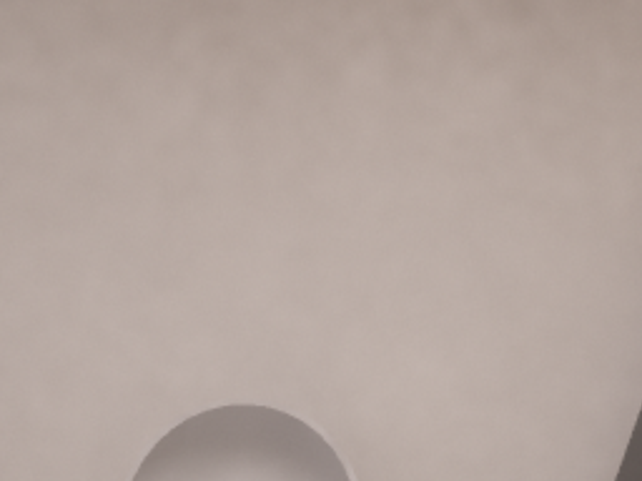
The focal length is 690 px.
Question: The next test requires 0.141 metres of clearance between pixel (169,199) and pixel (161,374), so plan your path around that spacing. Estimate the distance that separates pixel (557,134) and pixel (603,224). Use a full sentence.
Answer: The vector from pixel (557,134) to pixel (603,224) has a length of 0.053 metres.

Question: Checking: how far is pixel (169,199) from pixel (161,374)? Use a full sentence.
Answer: As the crow flies, pixel (169,199) to pixel (161,374) is 0.092 metres.

